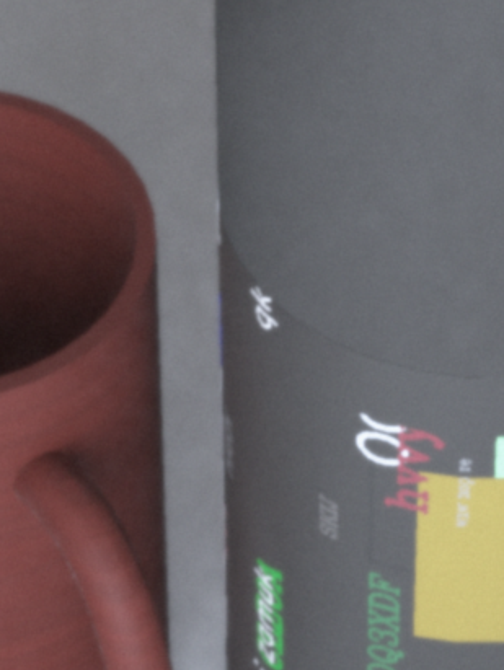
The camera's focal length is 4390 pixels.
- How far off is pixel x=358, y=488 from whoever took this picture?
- The depth is 24.4 in.
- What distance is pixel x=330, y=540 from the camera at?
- Approximately 24.8 in.
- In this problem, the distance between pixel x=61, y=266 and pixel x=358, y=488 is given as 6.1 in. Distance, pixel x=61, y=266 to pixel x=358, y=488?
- I get 6.1 in.
